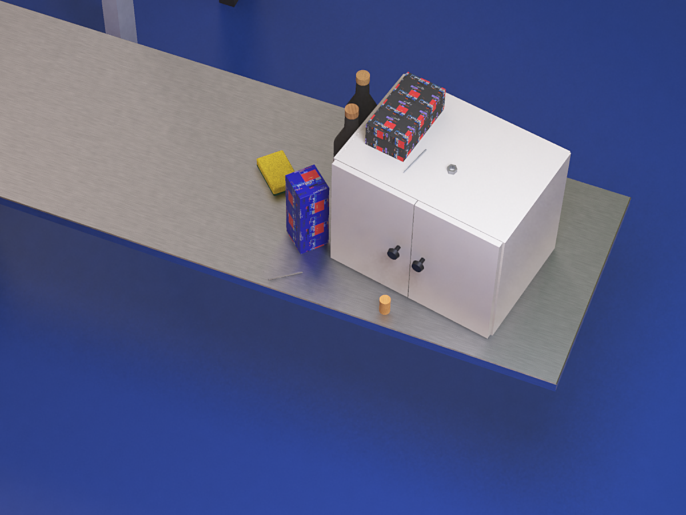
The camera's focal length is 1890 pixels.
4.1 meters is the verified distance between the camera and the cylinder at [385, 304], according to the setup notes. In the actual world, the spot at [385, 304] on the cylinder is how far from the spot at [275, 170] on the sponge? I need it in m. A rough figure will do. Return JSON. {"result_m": 0.5}
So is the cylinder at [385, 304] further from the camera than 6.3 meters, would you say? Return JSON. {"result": false}
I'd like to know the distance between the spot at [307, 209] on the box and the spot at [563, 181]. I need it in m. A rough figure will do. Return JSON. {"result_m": 0.6}
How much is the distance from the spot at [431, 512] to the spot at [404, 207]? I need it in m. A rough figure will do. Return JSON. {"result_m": 1}
